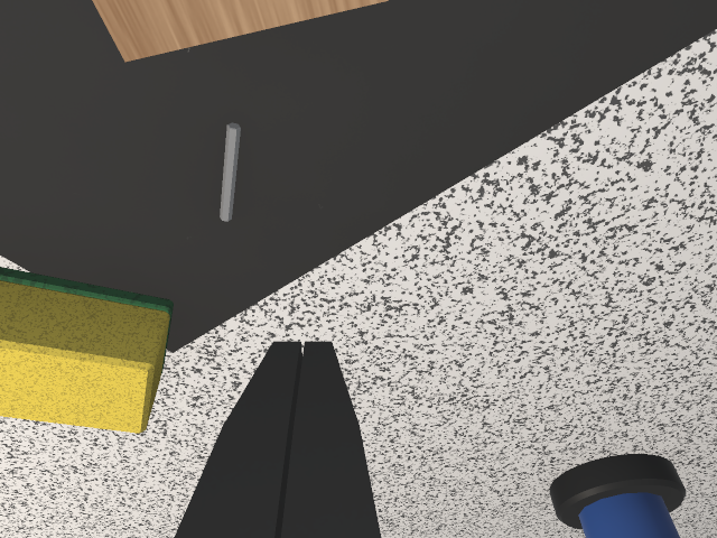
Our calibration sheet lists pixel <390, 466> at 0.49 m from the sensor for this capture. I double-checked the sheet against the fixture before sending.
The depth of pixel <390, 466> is 0.49 m.
